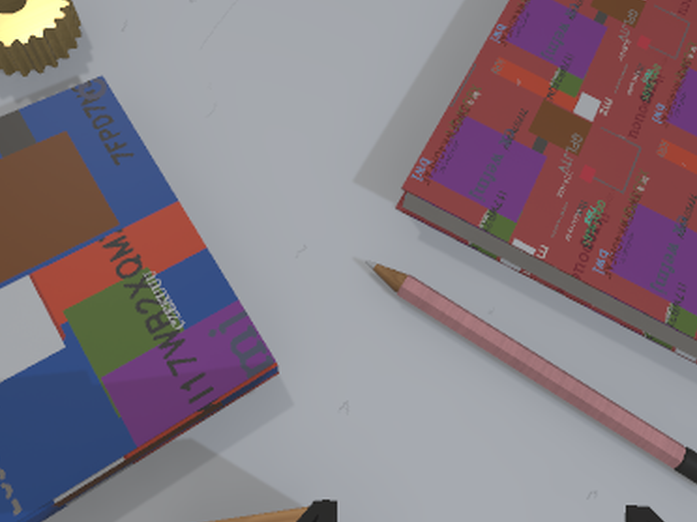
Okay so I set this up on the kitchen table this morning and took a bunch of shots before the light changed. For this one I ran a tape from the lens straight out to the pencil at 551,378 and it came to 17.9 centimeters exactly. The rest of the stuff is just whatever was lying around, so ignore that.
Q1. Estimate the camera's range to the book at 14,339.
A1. Around 17.1 centimeters

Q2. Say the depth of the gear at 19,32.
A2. Around 19.4 centimeters

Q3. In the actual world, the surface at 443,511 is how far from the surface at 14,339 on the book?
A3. Around 10.3 centimeters

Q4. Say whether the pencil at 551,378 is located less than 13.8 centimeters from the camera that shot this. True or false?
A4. False

